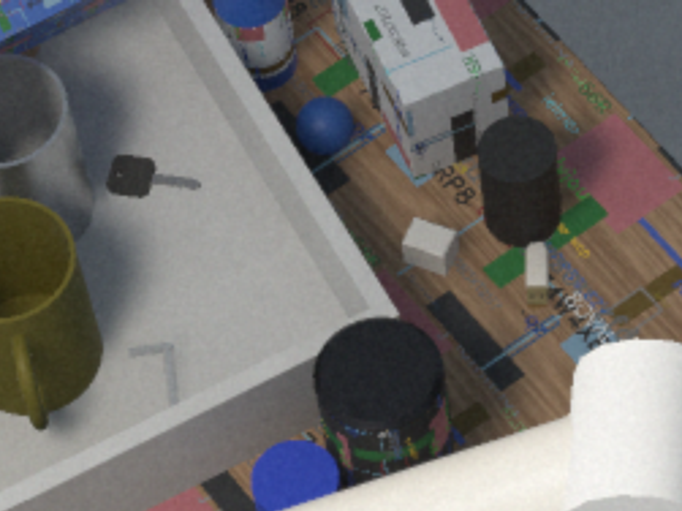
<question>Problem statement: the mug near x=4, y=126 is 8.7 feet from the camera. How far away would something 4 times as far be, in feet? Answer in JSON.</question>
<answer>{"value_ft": 34.8}</answer>
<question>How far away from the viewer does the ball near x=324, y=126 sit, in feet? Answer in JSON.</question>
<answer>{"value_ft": 8.7}</answer>
